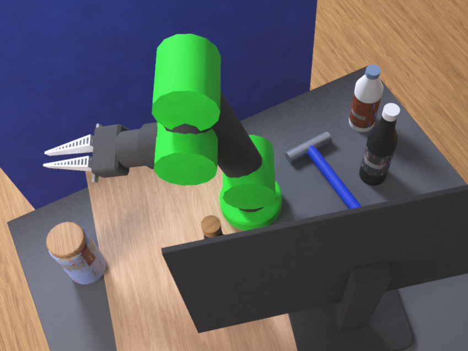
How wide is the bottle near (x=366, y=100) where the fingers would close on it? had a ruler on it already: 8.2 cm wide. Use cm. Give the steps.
Physical size ≈ 8.2 cm (from the question)
There's nothing to calculate: the width is 8.2 cm.
